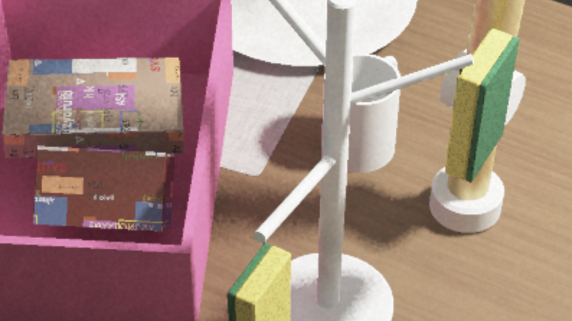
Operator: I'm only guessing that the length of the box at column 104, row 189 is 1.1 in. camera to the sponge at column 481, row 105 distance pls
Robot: 43.5 in
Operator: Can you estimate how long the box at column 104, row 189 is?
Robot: 5.2 in
